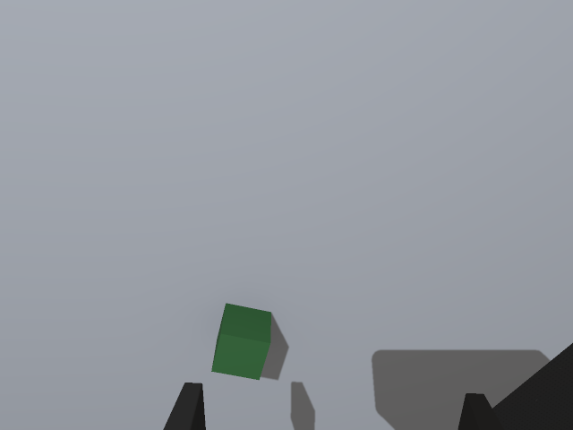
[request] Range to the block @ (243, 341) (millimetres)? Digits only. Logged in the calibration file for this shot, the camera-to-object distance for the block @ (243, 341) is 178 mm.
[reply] 178
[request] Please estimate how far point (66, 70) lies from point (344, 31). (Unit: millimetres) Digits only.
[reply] 85
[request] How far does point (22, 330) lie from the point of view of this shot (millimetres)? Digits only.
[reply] 197
